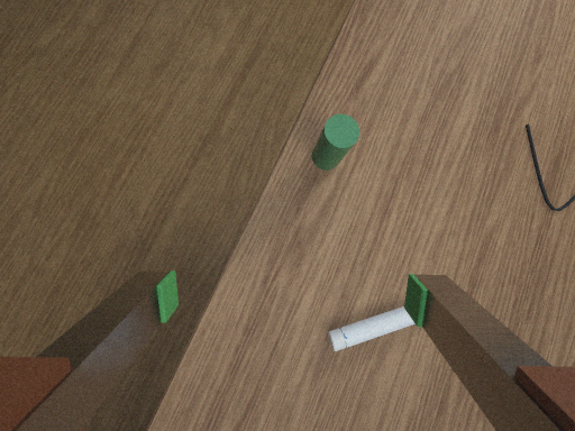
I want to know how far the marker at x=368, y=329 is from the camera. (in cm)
23.2
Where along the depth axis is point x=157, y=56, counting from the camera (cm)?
106.4
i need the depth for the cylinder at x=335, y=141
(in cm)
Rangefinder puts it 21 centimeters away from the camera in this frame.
21
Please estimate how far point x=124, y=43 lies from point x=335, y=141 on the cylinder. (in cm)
124
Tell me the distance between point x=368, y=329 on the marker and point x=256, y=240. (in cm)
12.3
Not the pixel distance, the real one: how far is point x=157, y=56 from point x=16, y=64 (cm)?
50.4
